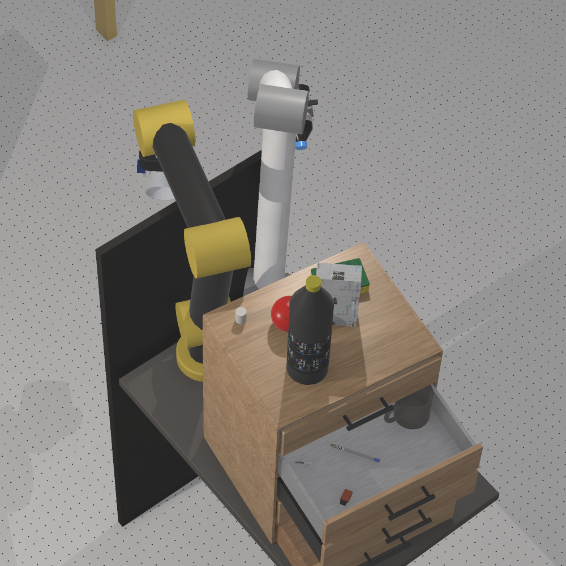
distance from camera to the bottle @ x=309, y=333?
around 3.93 meters
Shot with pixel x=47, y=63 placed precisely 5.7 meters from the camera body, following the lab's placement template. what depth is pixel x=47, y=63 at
5.7 meters
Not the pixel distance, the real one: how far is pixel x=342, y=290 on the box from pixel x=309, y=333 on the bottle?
around 0.16 meters
